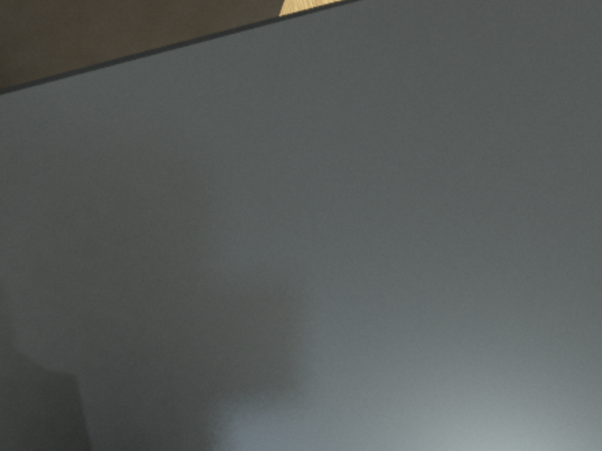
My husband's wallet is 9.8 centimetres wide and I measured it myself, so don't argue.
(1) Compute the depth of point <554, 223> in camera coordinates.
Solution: 14.8 centimetres
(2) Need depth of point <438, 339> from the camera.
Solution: 14.1 centimetres
